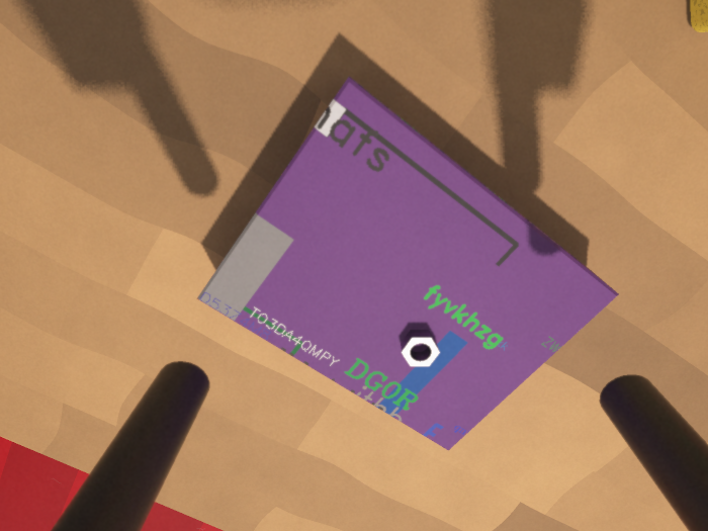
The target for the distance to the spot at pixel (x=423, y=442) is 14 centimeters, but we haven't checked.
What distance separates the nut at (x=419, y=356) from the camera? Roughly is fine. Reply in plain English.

I'd estimate 14 centimeters.

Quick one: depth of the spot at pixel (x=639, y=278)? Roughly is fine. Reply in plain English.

Somewhere near 16 centimeters.

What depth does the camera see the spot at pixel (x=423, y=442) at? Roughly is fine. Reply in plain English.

The depth is 18 centimeters.

